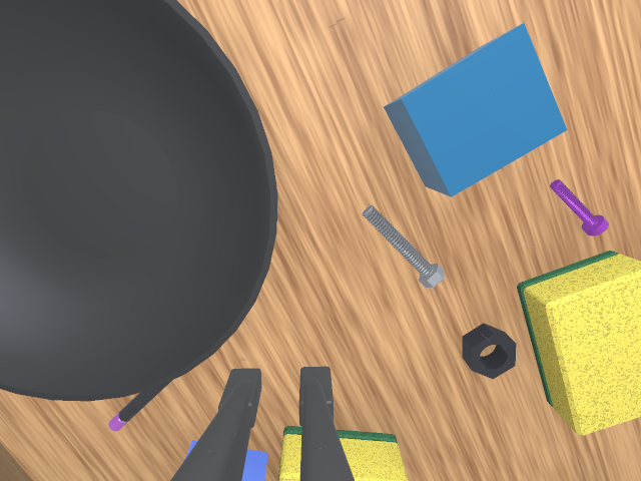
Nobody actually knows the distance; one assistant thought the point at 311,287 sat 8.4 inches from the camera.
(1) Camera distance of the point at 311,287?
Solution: It's roughly 8.5 inches from the lens.
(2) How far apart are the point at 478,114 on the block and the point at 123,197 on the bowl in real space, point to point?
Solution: Around 6.9 inches.
